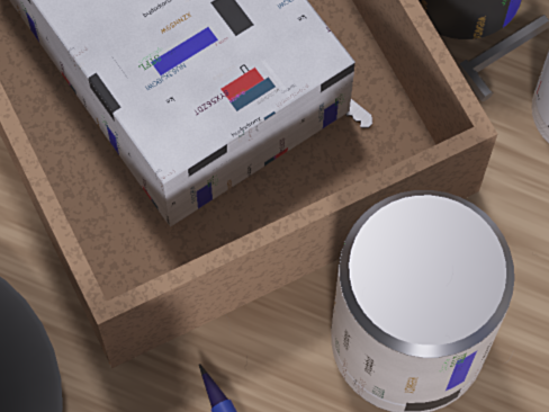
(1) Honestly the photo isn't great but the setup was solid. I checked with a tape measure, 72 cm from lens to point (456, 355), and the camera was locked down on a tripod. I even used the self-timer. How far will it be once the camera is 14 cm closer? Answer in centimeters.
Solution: 58 cm
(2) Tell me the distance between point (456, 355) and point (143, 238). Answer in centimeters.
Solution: 19.1 cm
